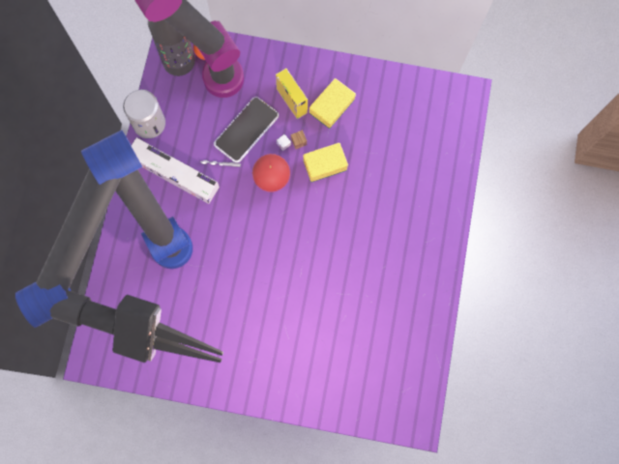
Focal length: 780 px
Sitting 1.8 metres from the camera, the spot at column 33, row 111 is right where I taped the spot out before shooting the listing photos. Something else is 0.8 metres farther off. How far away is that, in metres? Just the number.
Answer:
2.6
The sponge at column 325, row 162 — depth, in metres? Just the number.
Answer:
1.61
